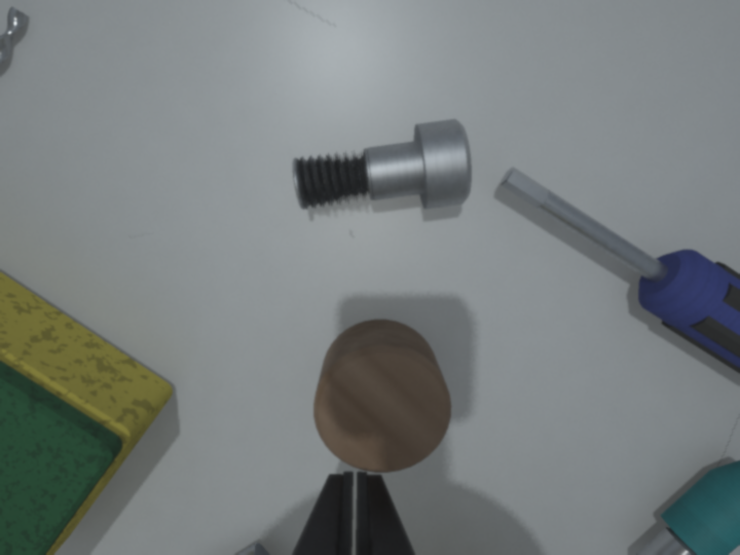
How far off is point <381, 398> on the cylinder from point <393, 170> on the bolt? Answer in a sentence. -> They're about 49 mm apart.
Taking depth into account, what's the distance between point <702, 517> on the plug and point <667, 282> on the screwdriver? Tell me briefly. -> approx 65 mm
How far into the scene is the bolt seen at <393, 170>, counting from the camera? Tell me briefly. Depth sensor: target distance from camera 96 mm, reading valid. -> 96 mm.
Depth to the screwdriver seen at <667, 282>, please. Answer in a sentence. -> It's 103 mm away.
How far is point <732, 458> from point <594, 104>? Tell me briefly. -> 106 mm
